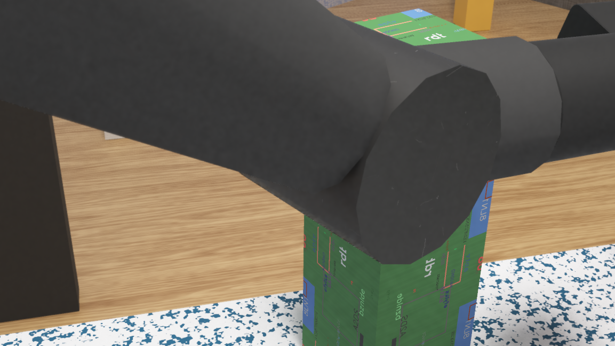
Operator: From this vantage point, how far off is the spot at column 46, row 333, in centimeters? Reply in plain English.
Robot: It's 50.7 cm away.
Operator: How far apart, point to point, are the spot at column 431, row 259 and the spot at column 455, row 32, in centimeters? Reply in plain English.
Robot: Straight line: 11.3 cm.
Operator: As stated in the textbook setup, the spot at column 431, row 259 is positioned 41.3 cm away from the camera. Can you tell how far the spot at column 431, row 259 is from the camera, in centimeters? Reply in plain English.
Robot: It's 41.3 cm away.
